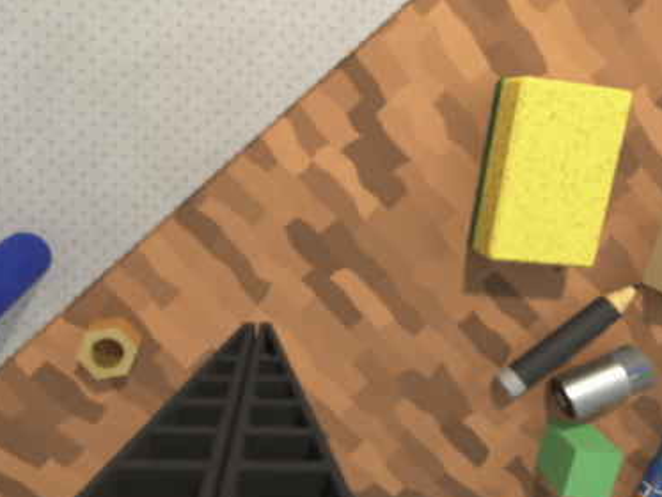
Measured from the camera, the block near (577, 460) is 32.4 centimeters away.
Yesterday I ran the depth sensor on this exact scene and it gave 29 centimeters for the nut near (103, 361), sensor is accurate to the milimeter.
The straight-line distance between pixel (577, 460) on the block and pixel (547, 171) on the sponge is 17 centimeters.
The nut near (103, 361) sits 29 centimeters from the camera.
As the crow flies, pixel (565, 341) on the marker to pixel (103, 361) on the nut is 25.4 centimeters.
